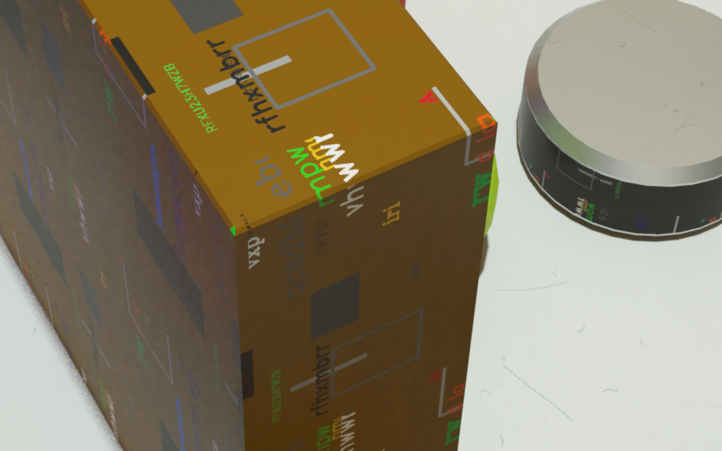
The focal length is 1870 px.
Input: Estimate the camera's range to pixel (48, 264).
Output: 561 millimeters
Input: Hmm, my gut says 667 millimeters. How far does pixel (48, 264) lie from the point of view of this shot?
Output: 561 millimeters
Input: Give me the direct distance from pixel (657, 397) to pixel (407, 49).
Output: 230 millimeters
